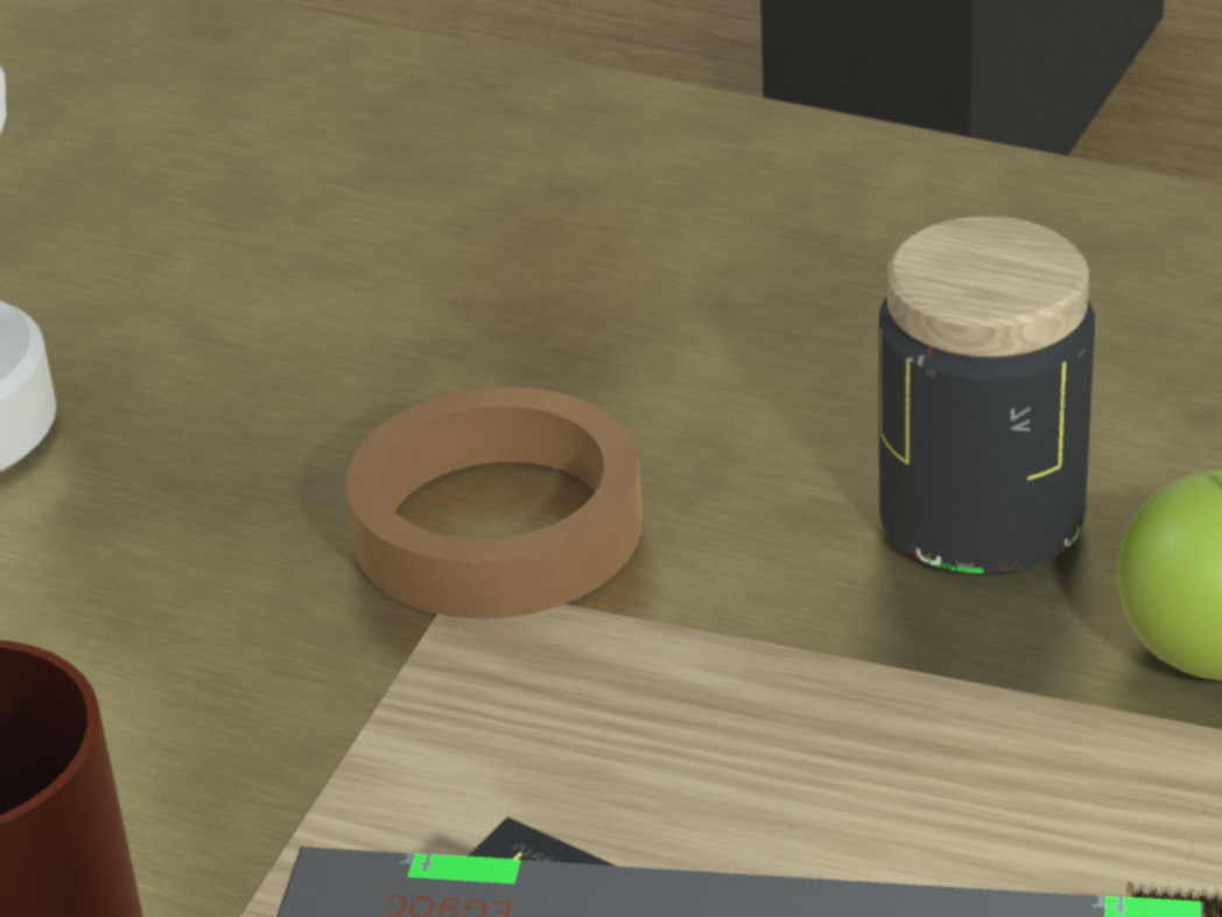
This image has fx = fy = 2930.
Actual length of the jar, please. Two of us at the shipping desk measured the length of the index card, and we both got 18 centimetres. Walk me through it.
Depth ≈ 96.4 cm
Endpoints: (986, 217), (986, 575)
Span in pixels = 575 - 217 = 358 px
Real span = depth · span in pixels / focal length = 96.4 · 358 / 2930 = 11.8 cm
